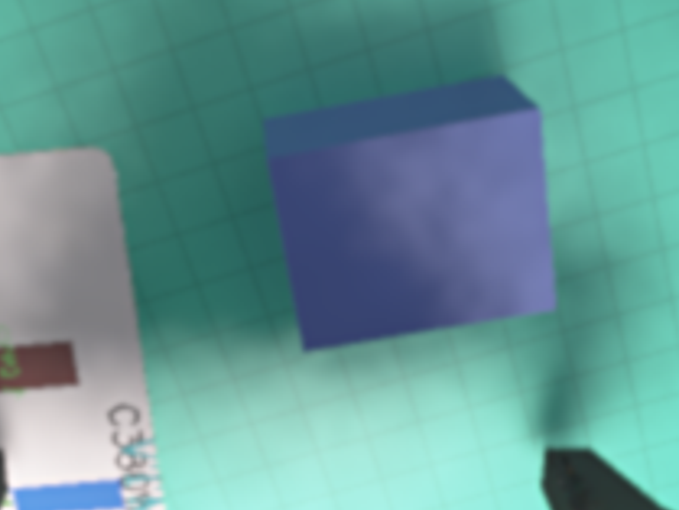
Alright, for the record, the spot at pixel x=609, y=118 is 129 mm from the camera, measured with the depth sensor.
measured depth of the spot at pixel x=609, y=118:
129 mm
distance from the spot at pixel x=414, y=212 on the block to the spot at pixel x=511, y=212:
10 mm
